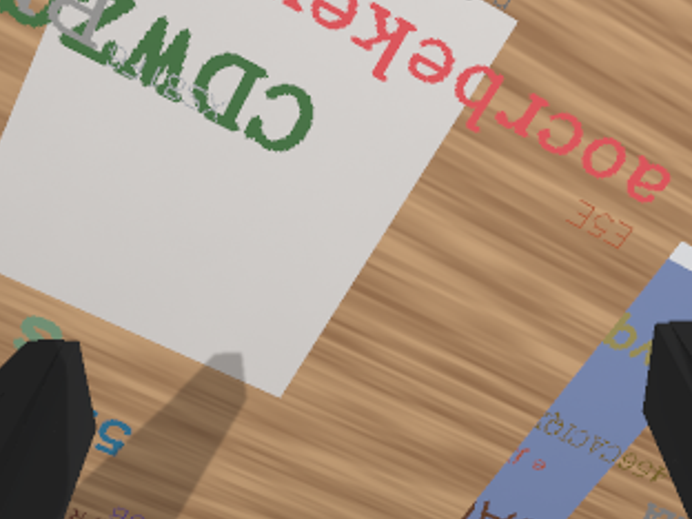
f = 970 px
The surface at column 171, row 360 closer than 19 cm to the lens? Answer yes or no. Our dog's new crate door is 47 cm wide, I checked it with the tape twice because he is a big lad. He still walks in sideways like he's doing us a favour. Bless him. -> No
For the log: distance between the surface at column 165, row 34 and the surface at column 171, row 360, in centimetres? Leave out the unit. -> 8.1
